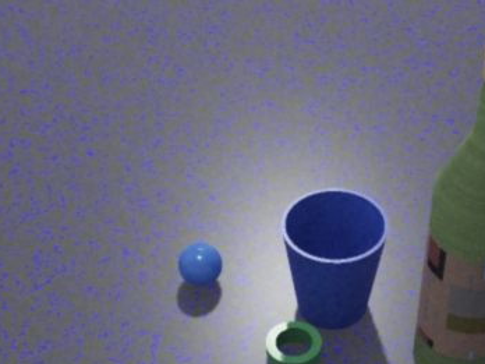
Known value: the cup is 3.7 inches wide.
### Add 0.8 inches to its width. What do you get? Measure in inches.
4.5

